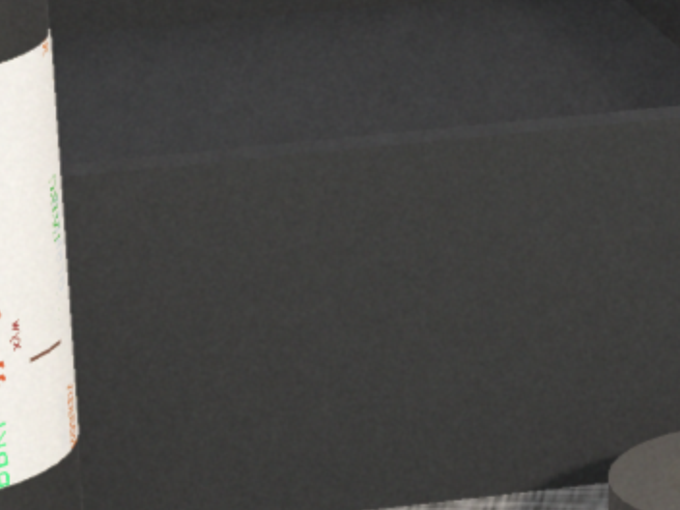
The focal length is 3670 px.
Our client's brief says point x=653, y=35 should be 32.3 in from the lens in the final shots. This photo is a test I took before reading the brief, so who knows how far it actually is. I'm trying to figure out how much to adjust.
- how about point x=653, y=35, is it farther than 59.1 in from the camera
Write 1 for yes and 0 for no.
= 0
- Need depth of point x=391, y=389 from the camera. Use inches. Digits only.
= 28.5
